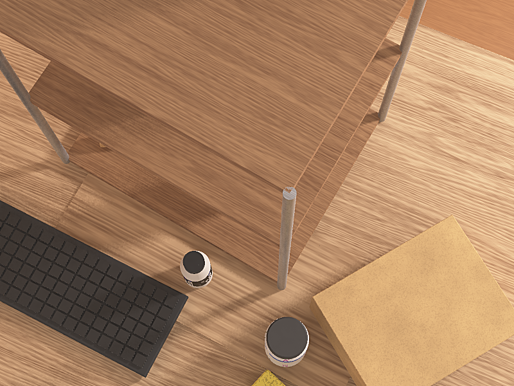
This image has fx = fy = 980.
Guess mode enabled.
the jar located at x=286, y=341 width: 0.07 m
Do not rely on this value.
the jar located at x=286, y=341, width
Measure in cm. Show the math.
Distance from the camera ~ 131.8 cm
Opposite edges: (265, 341), (308, 341)
Size in the image = 308 - 265 = 43 px
Physical size = distance from the camera * size in the image / focal length = 131.8 * 43 / 980 = 5.8 cm
